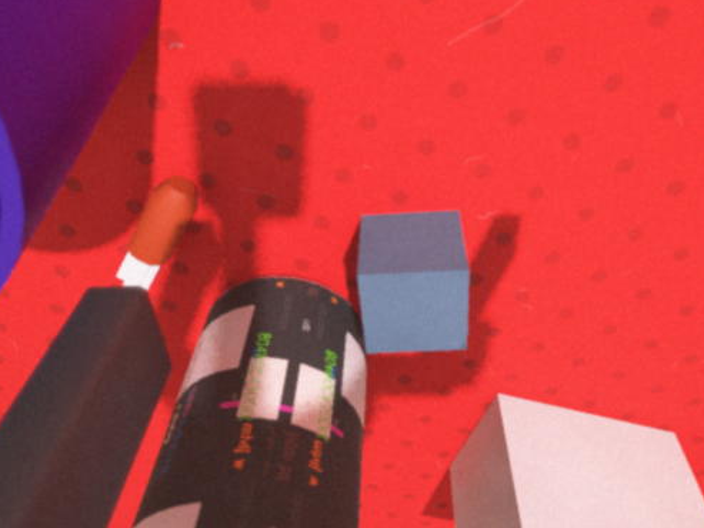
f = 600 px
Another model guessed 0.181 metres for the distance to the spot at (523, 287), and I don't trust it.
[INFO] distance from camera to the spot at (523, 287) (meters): 0.228
